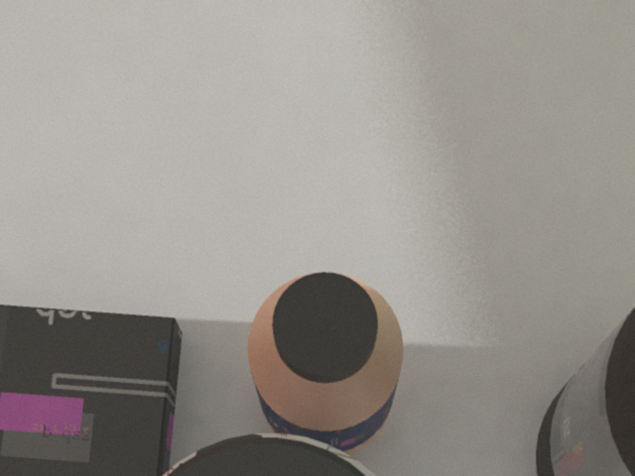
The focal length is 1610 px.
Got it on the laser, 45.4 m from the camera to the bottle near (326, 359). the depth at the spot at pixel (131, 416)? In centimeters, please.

about 54.6 centimetres

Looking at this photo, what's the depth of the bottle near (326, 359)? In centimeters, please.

About 45.4 centimetres, going by the photo. Is 45.4 m a typo?

